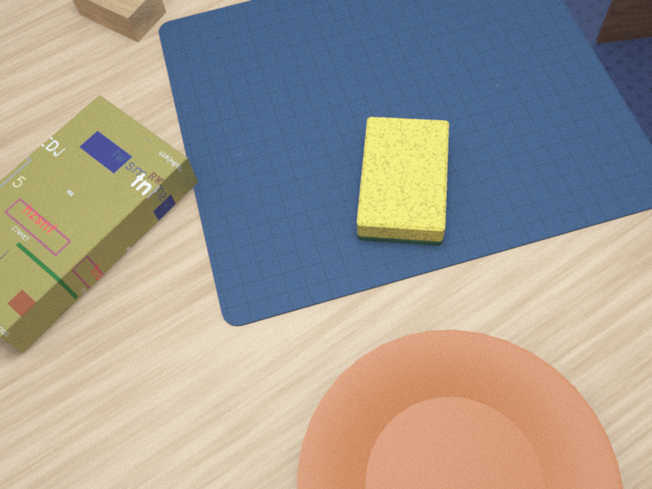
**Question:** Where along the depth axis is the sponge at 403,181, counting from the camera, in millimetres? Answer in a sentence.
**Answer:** Along the camera's viewing axis, the sponge at 403,181 is 505 mm out.

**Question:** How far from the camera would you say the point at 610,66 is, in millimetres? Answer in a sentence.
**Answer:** The depth of the point at 610,66 is 1733 mm.

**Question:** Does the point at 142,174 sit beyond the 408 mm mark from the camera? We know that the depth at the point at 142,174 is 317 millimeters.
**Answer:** no

